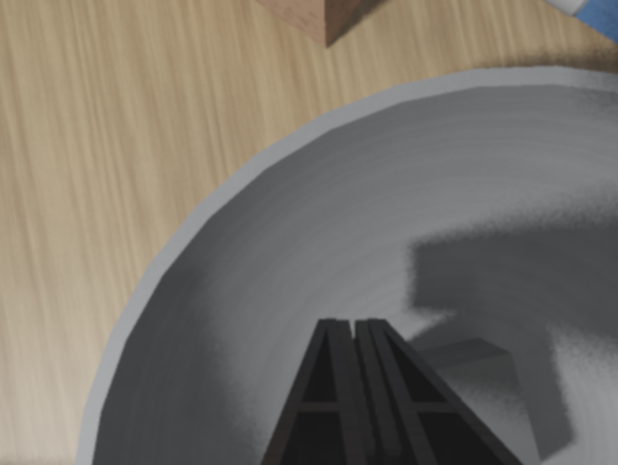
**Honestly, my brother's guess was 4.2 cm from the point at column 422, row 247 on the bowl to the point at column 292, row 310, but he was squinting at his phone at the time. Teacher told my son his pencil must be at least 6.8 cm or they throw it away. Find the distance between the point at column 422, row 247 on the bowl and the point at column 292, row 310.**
3.4 cm.

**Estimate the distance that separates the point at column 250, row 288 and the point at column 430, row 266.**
4.6 cm.

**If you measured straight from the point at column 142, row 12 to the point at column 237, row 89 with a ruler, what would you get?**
3.4 cm.

